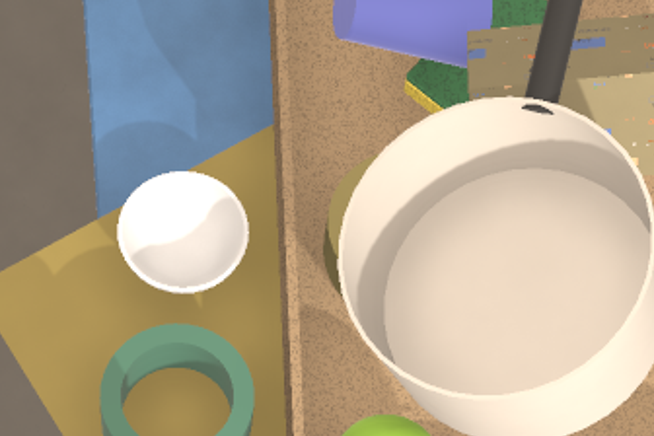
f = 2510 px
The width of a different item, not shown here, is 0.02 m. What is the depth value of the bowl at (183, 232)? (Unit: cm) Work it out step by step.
Actual size ≈ 8.7 cm
Edge pixels: (139, 187), (227, 275)
Size in the image = √((227 - 139)² + (275 - 187)²) = 124 px
Distance from the camera = focal length × actual size / size in the image = 2510 × 8.7 / 124 = 176.1 cm
